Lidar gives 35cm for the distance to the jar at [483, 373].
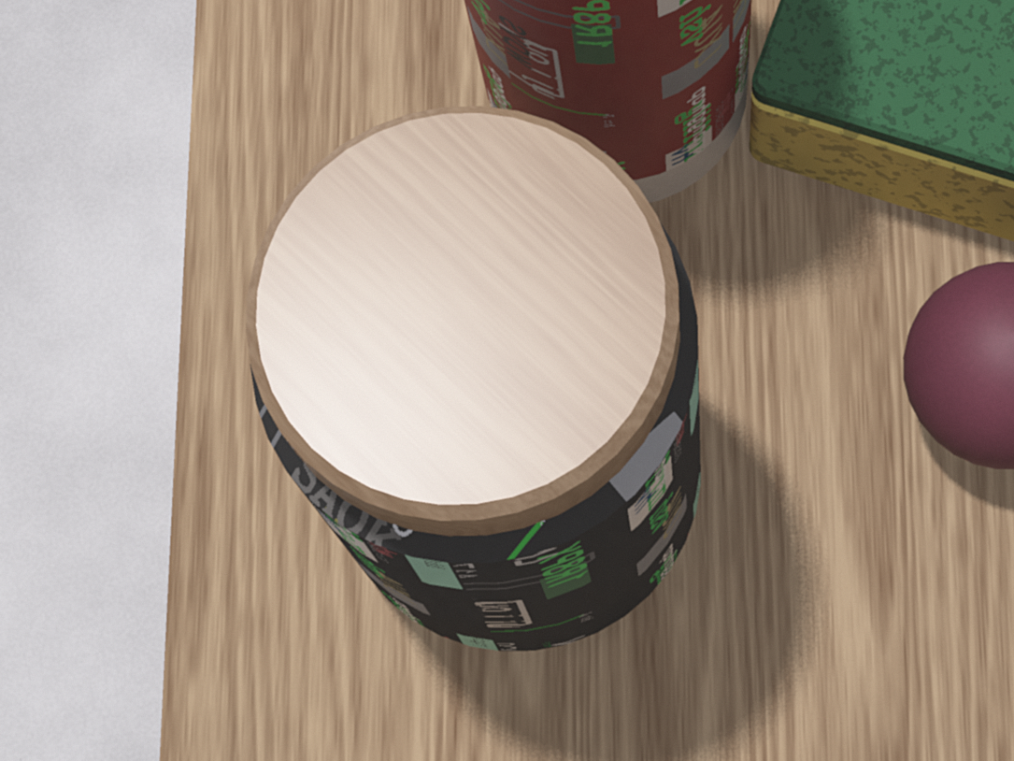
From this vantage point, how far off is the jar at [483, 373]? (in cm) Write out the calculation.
Depth ≈ 35.0 cm (given)
No estimate is needed, so the answer is 35.0 cm.
